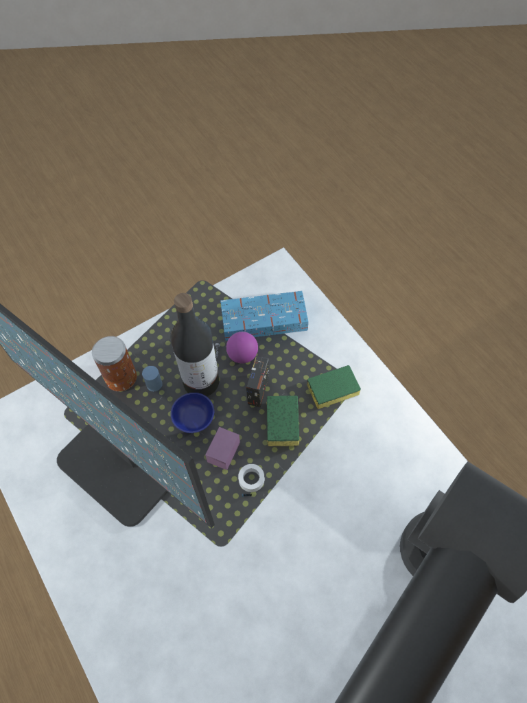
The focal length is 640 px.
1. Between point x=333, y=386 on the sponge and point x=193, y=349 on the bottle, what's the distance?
About 12.4 inches.
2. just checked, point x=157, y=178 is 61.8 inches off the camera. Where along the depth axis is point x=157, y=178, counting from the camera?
61.8 inches.
